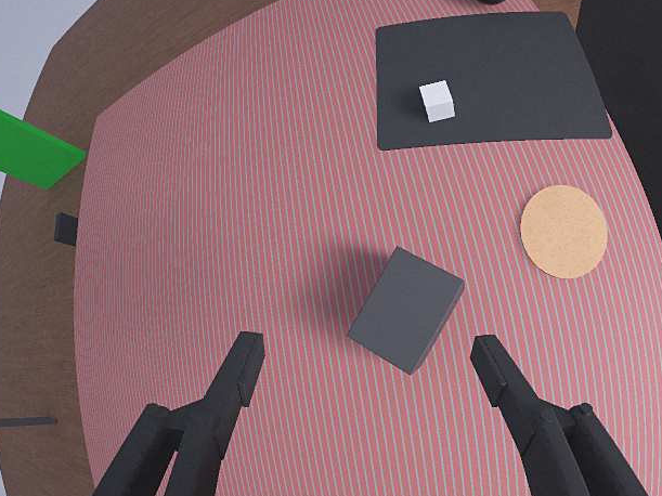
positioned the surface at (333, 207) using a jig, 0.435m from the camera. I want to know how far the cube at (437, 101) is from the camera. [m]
0.375

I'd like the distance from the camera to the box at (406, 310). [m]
0.303

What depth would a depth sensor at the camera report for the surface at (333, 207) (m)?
0.435

